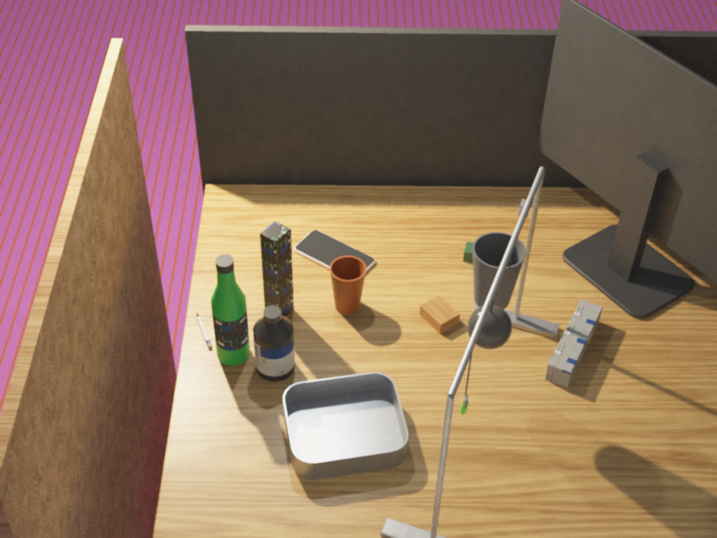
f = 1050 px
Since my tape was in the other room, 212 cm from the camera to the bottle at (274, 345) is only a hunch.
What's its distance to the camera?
177 cm
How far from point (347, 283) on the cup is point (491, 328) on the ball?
42 cm
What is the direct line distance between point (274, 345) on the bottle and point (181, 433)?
21 cm
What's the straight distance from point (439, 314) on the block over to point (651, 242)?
50 cm
